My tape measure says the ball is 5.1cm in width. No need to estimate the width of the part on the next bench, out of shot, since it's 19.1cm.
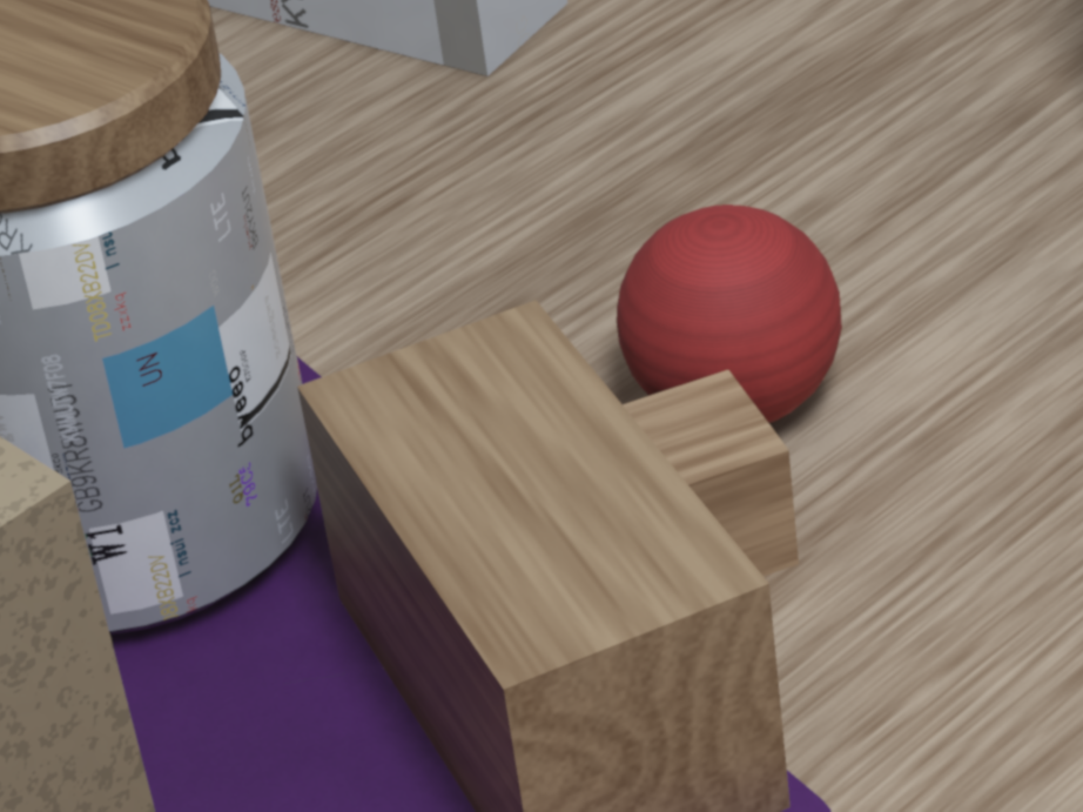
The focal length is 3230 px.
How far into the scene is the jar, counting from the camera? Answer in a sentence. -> Measured from the camera, the jar is 65.7cm away.
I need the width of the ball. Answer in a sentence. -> Width-wise, the ball comes in at 5.1cm.
